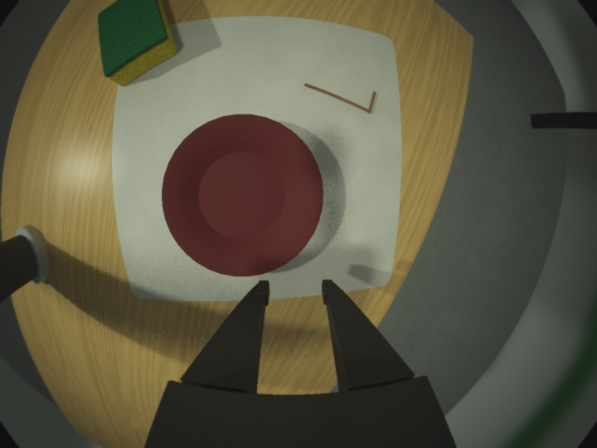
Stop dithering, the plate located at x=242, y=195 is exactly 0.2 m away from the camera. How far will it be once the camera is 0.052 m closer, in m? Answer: 0.148 m.
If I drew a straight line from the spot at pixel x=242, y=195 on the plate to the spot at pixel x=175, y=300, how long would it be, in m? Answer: 0.143 m.
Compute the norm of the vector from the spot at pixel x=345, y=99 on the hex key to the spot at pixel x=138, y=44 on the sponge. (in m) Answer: 0.212 m.
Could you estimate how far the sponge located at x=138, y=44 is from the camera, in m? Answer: 0.117 m.
